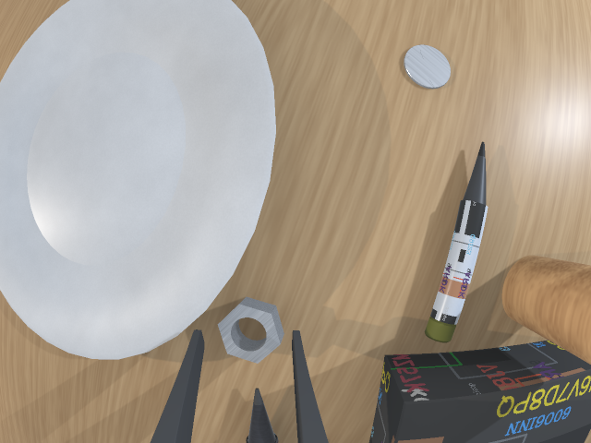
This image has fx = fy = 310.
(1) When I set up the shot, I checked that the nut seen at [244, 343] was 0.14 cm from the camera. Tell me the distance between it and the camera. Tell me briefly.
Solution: About 0.137 m, going by the photo. Is 0.14 cm a typo?
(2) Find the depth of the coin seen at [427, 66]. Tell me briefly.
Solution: The depth is 0.133 m.
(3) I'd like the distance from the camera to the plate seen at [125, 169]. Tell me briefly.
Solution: 0.146 m from the camera.
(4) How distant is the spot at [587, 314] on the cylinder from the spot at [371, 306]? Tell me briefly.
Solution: Estimated: 0.095 m.
